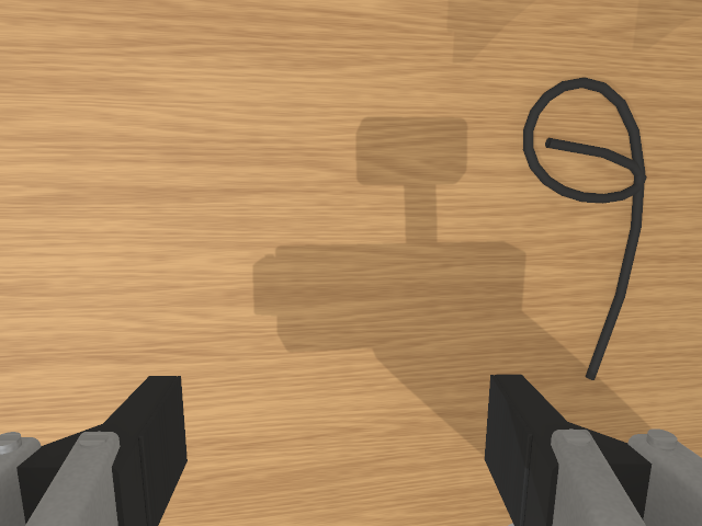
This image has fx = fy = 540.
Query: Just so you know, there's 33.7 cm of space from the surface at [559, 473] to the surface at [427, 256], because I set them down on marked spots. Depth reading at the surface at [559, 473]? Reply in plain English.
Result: Depth: 11.6 cm.
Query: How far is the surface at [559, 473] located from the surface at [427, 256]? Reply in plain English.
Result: It's 33.7 cm.
